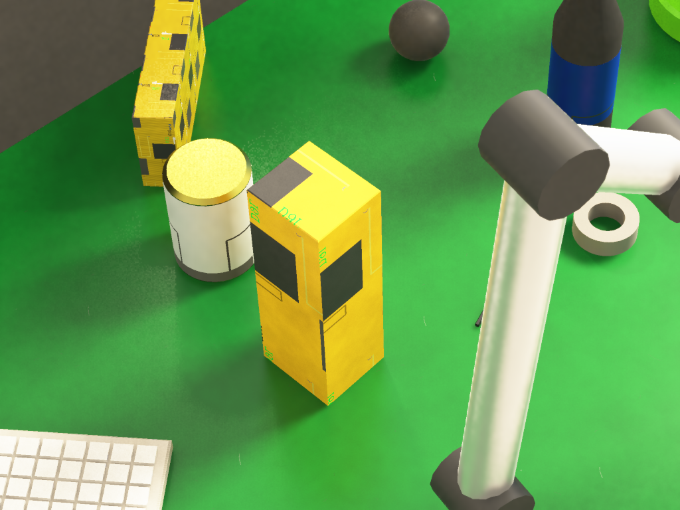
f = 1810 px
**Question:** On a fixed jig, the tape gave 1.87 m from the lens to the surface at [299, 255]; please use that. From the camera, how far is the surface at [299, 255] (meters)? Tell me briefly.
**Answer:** Depth: 1.87 m.

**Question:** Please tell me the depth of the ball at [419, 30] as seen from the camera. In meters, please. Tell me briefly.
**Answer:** The depth is 2.33 m.

